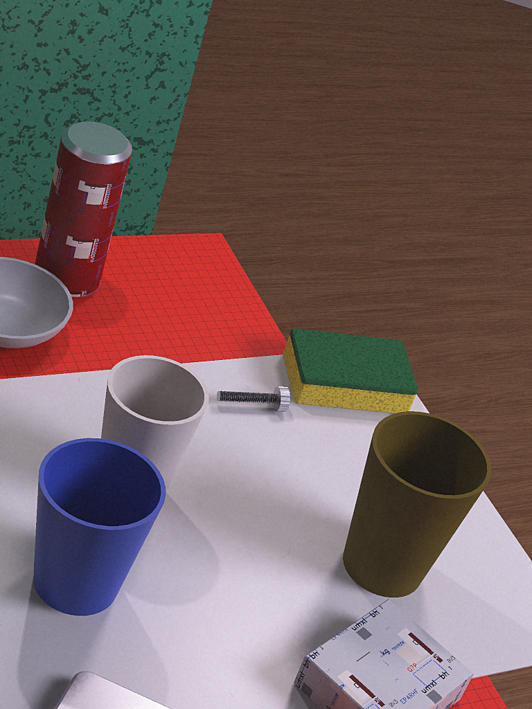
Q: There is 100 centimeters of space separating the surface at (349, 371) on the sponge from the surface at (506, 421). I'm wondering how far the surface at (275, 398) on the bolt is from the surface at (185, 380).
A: Around 11.4 centimeters
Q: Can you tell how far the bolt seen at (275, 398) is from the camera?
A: Around 92.9 centimeters
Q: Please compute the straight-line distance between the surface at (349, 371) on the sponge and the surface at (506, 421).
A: 100 centimeters
